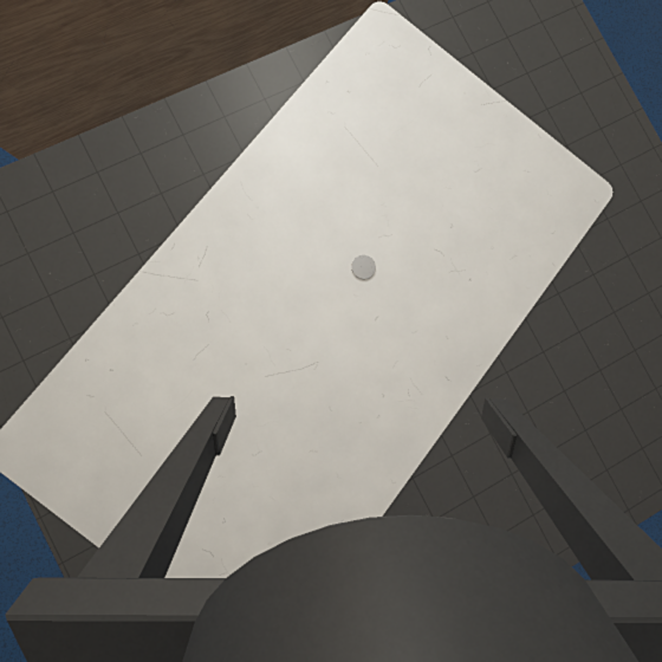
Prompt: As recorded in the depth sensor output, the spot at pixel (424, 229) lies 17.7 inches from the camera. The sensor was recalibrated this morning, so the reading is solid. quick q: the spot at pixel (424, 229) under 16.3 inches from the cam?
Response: no

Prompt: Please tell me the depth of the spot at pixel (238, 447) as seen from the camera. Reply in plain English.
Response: It's 16.3 inches away.

